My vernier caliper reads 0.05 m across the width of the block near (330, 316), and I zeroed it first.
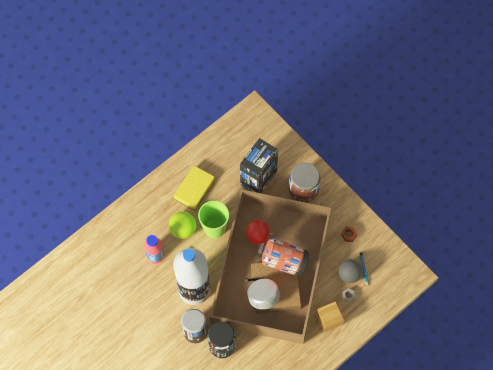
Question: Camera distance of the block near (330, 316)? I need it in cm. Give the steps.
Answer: Physical size ≈ 5.0 cm (given)
Endpoints: (319, 321), (340, 312)
Apparent size = √((340 − 319)² + (321 − 312)²) = 23 px
Focal length ≈ 1170 px
Depth = focal length × physical size ÷ apparent size = 1170 × 5.0 ÷ 23 = 254.3 cm
